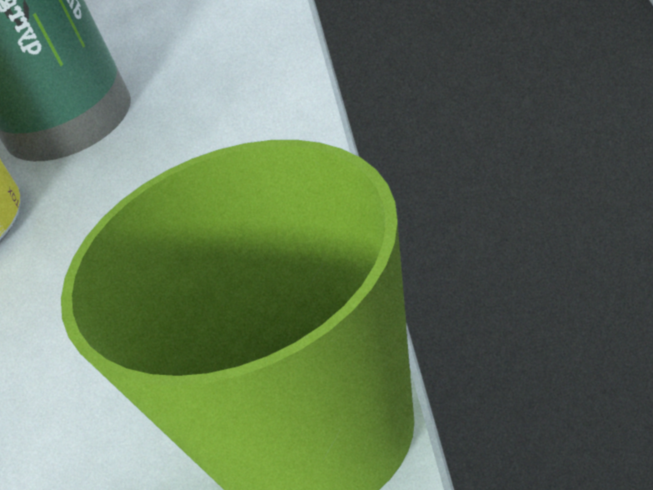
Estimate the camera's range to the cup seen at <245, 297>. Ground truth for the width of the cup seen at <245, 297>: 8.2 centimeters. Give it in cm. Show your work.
True size ≈ 8.2 cm (given)
Edge pixels: (145, 183), (412, 436)
Apparent size = √((412 - 145)² + (436 - 183)²) = 368 px
Focal length ≈ 1100 px
Depth = focal length · true size / apparent size = 1100 · 8.2 / 368 = 24.5 cm
